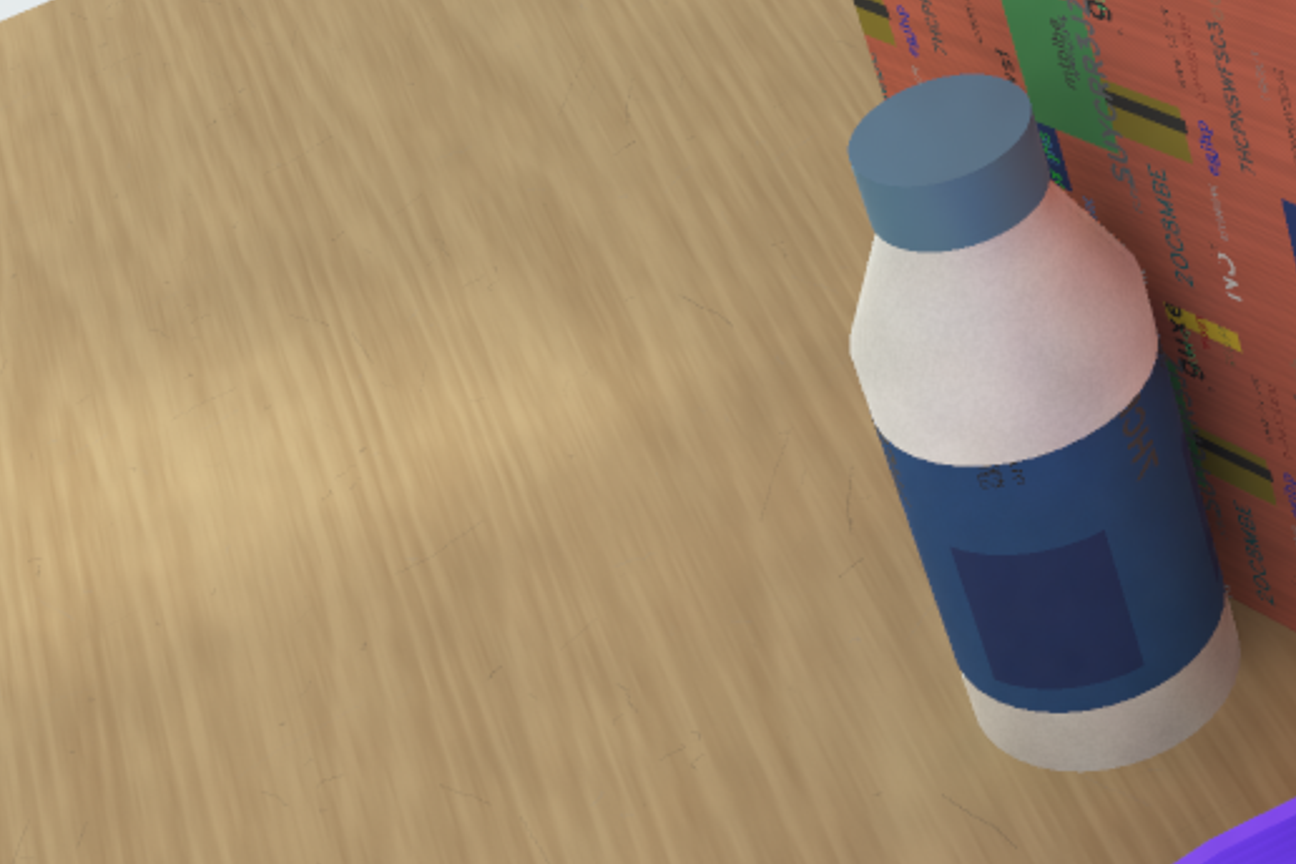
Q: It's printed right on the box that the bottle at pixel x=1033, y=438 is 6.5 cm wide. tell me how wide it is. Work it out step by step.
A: Real size ≈ 6.5 cm (your figure)
No estimate is needed, so the answer is 6.5 cm.
